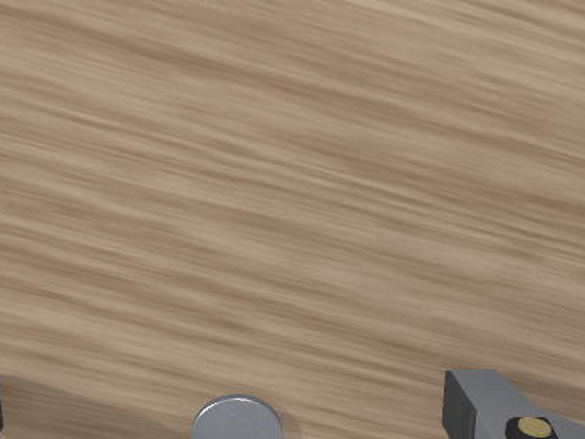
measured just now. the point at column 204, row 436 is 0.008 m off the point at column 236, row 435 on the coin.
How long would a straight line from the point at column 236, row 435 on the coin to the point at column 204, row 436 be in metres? 0.008 m
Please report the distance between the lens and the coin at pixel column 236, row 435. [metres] 0.136 m
